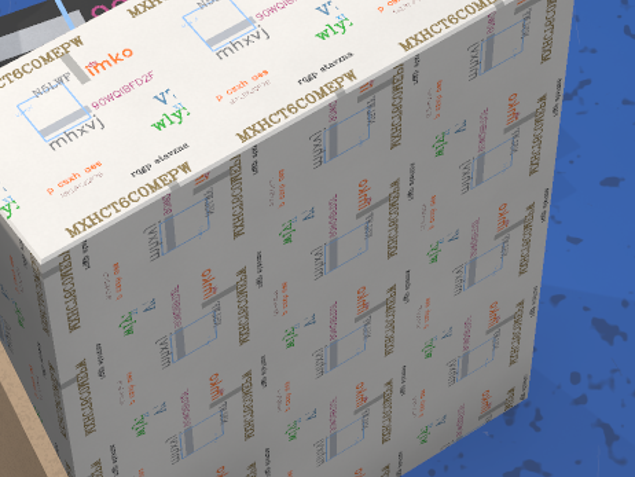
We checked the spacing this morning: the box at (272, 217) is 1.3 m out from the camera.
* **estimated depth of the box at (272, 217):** 1.3 m.
